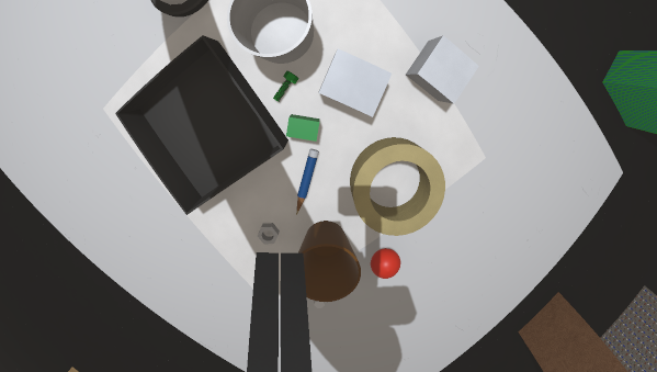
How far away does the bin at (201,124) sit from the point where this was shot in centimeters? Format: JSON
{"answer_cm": 41.2}
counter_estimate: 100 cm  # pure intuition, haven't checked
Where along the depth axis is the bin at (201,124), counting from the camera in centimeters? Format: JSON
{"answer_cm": 41.2}
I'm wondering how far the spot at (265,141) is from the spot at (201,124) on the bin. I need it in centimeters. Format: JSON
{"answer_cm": 9}
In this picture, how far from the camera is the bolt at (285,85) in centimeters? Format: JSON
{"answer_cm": 39.3}
